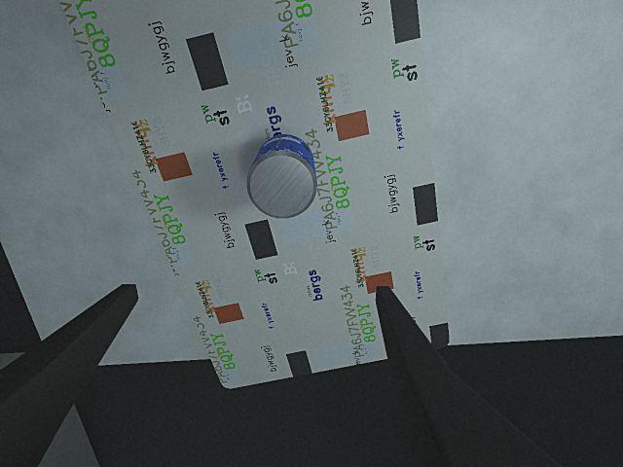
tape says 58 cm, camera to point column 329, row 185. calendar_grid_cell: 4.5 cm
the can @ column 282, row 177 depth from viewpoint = 44.6 cm.
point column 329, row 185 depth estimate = 58 cm.
